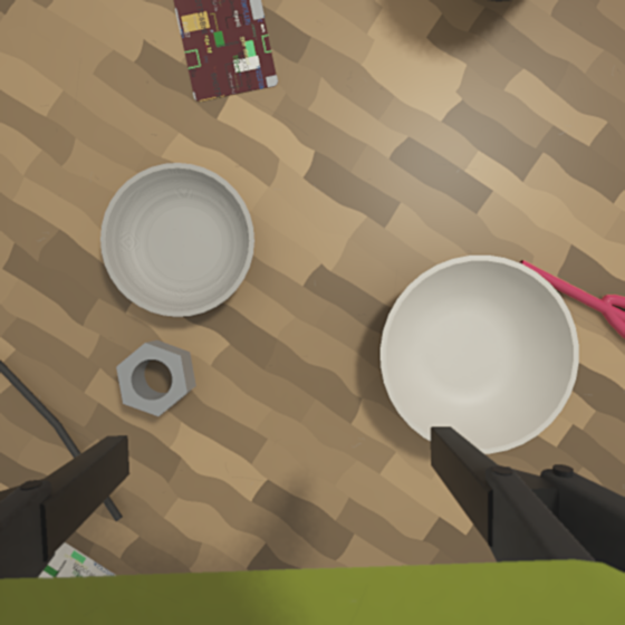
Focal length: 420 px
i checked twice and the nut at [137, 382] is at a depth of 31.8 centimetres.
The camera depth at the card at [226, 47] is 32.8 centimetres.
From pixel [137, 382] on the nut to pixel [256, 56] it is 26.7 centimetres.
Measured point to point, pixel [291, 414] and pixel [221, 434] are 5.8 centimetres apart.
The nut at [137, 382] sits 31.8 centimetres from the camera.
